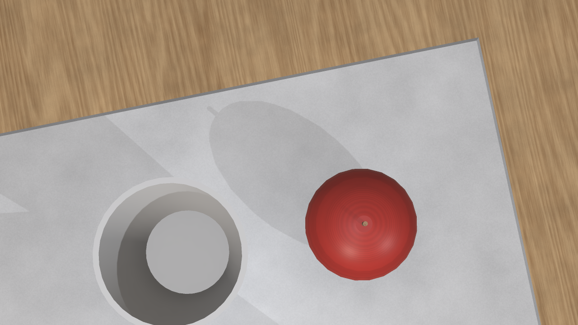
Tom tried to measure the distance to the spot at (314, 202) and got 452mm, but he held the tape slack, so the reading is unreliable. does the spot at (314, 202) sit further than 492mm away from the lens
Yes
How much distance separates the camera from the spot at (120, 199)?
533mm
